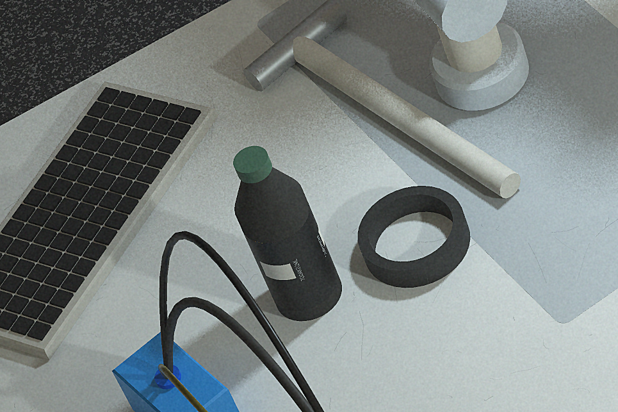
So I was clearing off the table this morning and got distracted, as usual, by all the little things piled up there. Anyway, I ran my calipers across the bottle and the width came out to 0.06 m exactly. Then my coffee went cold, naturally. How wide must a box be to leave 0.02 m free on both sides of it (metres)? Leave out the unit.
0.1
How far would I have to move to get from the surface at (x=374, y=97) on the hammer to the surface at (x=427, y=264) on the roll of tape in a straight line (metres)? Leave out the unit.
0.22
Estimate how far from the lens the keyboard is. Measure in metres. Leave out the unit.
2.48
